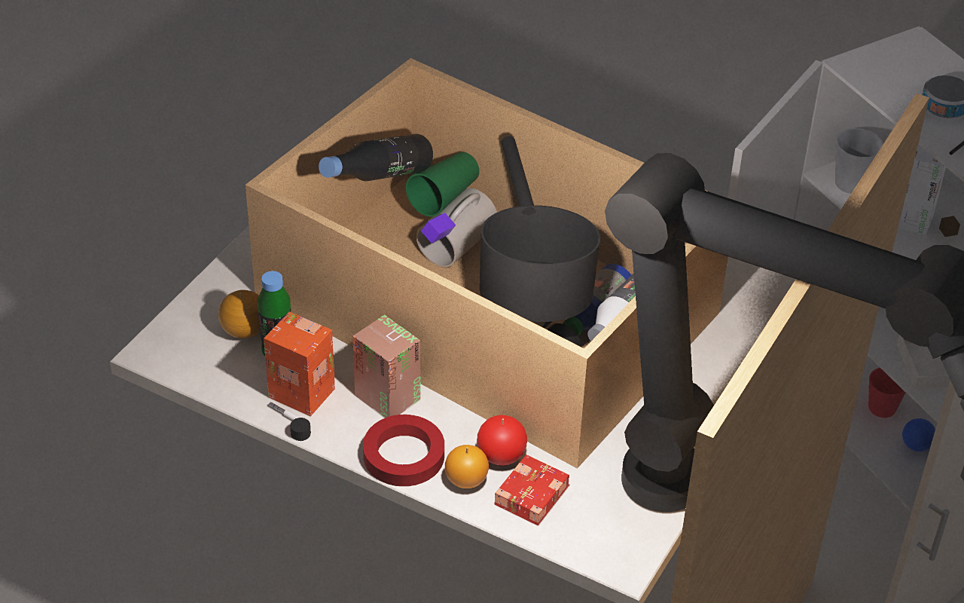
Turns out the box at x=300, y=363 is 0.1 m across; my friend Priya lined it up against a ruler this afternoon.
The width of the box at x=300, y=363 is 0.1 m.
